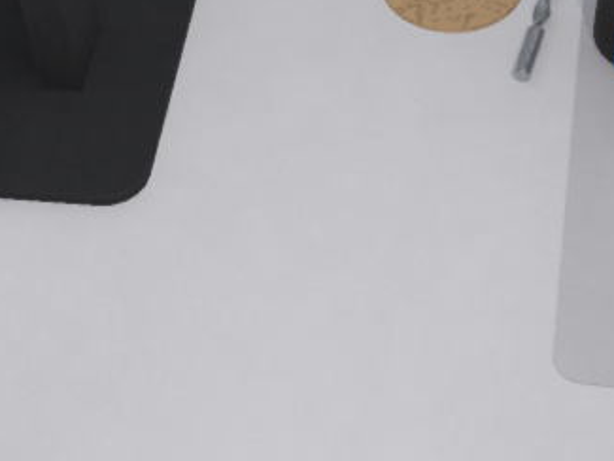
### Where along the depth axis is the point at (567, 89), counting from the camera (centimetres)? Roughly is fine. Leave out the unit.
96

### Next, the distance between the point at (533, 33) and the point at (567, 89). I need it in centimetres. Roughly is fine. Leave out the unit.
4

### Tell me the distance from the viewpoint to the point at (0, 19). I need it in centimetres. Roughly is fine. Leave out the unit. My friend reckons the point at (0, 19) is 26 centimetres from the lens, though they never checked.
101

